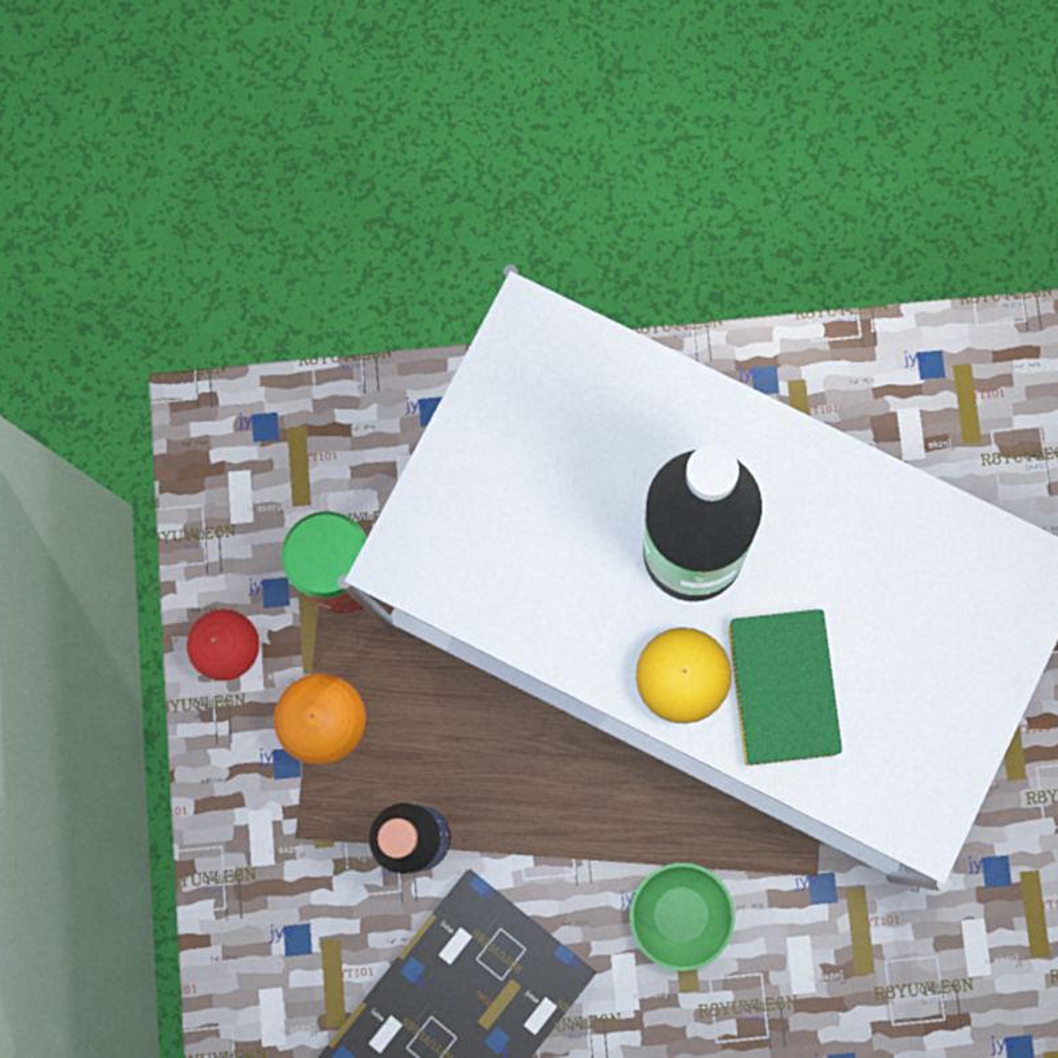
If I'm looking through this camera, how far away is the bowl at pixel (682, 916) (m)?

Roughly 1.55 meters.

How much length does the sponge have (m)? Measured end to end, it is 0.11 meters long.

0.11 meters.

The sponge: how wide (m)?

Roughly 0.07 meters.

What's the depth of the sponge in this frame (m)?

Roughly 1.34 meters.

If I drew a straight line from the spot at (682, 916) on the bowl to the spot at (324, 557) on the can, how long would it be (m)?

Roughly 0.45 meters.

